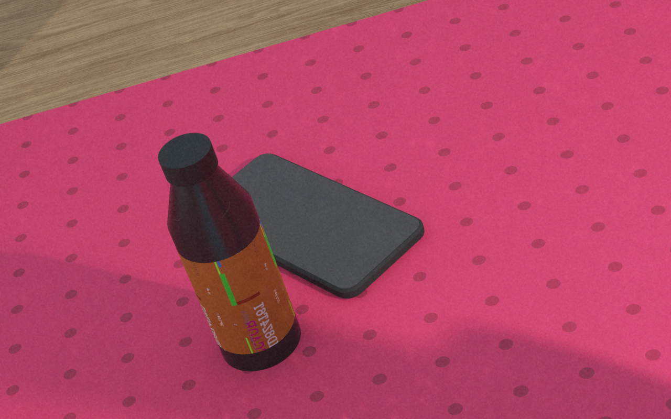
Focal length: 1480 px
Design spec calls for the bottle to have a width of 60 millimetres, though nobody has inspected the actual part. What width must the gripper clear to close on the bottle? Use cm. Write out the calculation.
Distance from the camera ≈ 83.1 cm
Edge pixels: (184, 268), (265, 234)
Size in pixels = √((265 − 184)² + (268 − 234)²) = 88 px
True size = distance from the camera × size in pixels ÷ focal length = 83.1 × 88 ÷ 1480 = 4.9 cm
